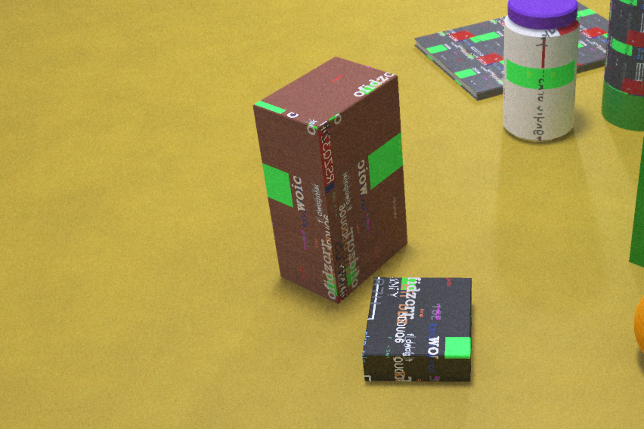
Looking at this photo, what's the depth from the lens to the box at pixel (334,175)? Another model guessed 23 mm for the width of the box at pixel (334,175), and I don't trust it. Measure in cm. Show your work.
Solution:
Physical size ≈ 10.8 cm
Opposite edges: (267, 191), (403, 169)
Size in pixels = √((403 - 267)² + (191 - 169)²) = 138 px
Focal length ≈ 900 px
Distance from the camera = focal length · physical size / size in pixels = 900 · 10.8 / 138 = 70.4 cm
